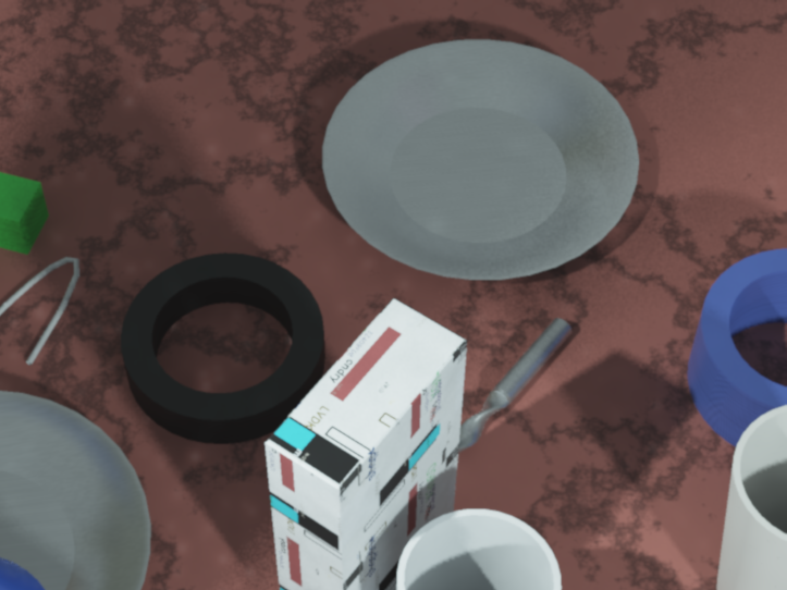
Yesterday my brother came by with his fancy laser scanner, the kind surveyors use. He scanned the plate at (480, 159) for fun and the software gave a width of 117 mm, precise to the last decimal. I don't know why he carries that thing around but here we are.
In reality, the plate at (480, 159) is 117 mm wide.
